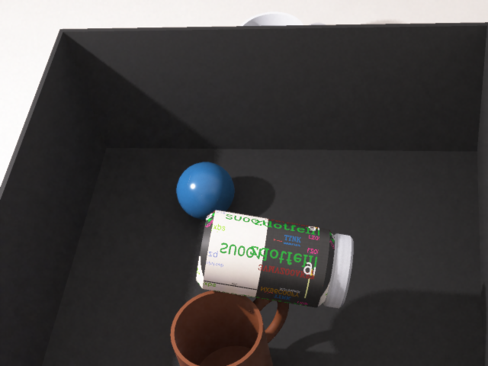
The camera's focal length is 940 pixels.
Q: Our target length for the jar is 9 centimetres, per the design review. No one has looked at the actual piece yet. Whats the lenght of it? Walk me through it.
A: Distance from the camera ≈ 73.0 cm
Edge pixels: (200, 248), (350, 273)
Span in pixels = √((350 - 200)² + (273 - 248)²) = 152 px
Actual span = distance from the camera × span in pixels / focal length = 73.0 × 152 / 940 = 11.8 cm
